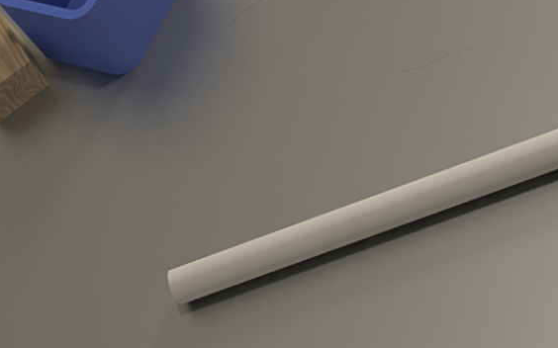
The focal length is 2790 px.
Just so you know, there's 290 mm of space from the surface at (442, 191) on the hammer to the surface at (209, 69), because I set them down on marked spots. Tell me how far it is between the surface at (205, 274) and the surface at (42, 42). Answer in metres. about 0.31 m
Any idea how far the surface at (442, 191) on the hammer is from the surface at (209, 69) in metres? 0.29 m
